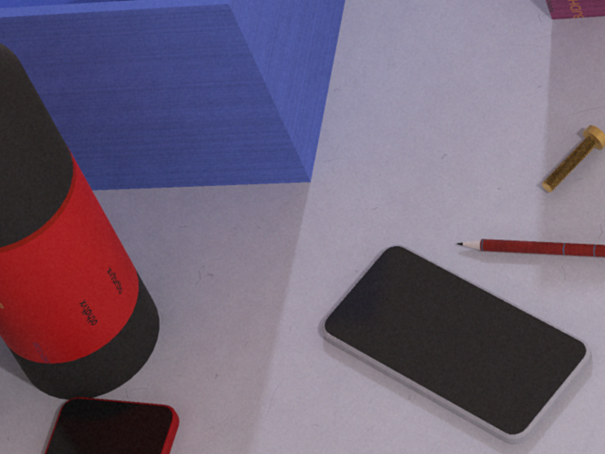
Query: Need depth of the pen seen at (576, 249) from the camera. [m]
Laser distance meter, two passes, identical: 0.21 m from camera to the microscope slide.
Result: 1.73 m.
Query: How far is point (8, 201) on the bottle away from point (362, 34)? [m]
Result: 0.34 m.
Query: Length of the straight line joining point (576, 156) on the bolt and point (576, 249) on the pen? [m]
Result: 0.06 m.
